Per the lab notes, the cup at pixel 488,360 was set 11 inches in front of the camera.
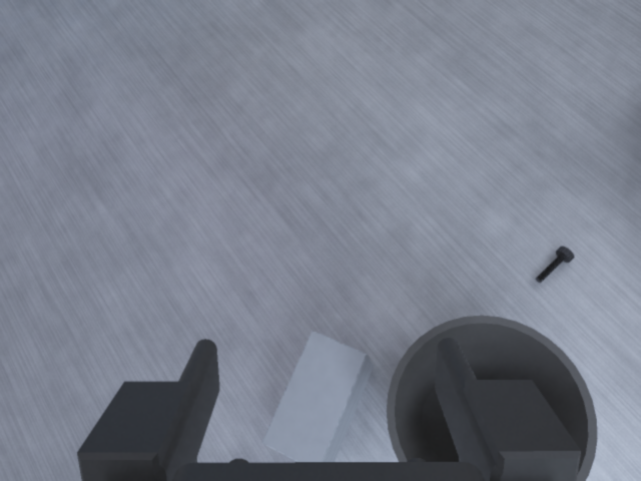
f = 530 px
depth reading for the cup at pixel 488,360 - 11 inches
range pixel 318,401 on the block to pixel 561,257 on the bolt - 7.1 inches
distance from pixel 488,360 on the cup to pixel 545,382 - 1.5 inches
